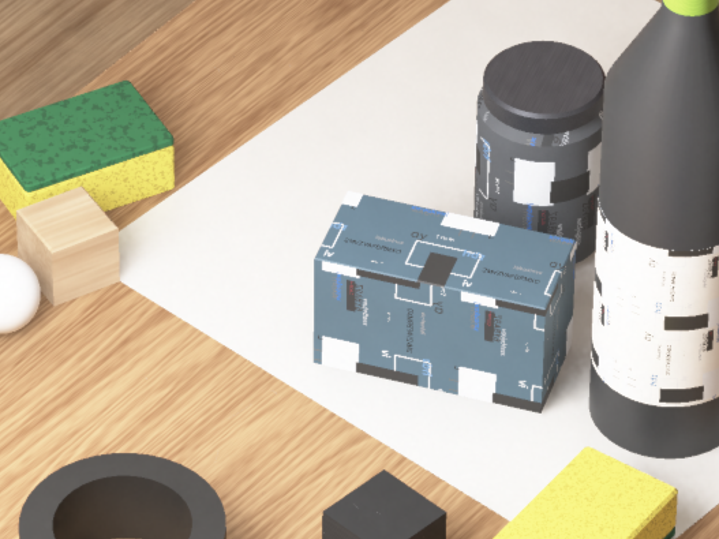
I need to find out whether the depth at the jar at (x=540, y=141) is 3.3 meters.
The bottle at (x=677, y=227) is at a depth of 2.9 meters.
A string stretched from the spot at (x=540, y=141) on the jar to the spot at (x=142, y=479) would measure 0.3 meters.
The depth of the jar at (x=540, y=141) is 3.1 meters.
